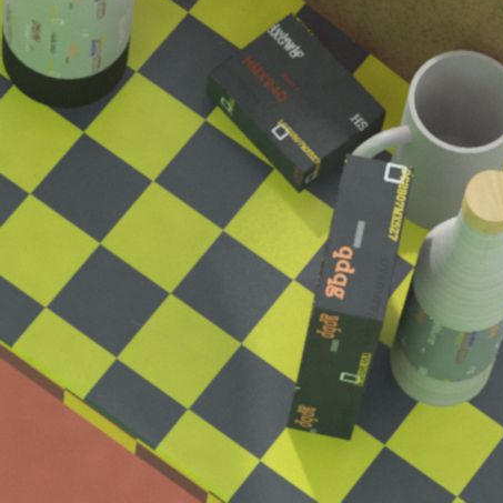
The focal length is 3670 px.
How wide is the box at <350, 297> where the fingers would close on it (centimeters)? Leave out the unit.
4

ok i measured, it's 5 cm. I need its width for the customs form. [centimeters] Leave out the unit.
5

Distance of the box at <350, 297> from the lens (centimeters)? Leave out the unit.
254

